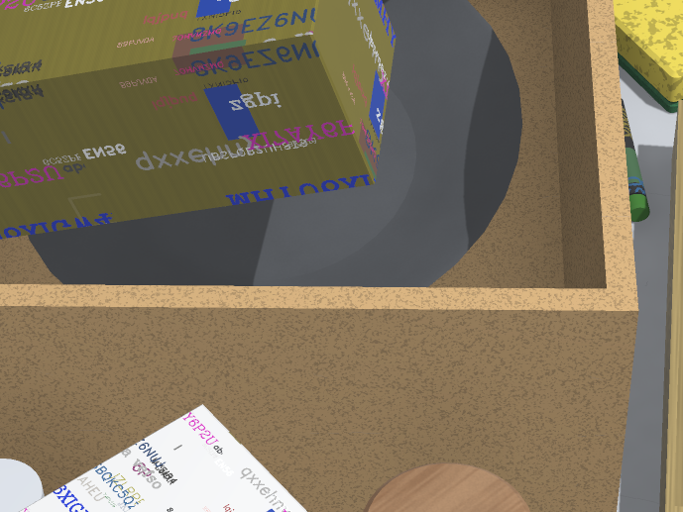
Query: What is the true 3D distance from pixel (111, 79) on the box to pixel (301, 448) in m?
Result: 0.144 metres
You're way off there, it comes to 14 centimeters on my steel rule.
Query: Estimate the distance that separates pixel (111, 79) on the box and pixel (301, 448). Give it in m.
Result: 0.14 metres
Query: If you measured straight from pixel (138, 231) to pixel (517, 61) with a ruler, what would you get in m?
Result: 0.238 metres
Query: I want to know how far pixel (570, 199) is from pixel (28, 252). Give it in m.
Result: 0.24 metres
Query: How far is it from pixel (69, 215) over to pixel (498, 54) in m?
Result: 0.203 metres
